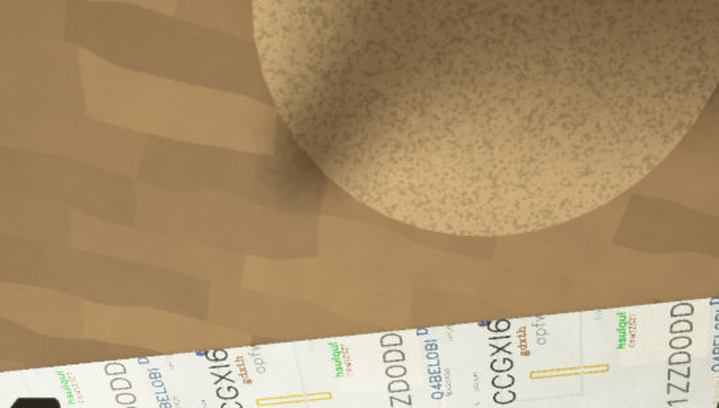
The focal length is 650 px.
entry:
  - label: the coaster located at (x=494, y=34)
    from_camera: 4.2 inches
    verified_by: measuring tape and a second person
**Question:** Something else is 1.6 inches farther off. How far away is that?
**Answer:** 5.8 inches

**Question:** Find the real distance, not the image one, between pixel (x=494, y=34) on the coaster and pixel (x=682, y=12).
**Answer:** About 1.2 inches

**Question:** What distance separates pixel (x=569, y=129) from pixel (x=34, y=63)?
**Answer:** About 3.7 inches

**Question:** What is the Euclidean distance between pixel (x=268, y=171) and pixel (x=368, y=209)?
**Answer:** About 0.8 inches

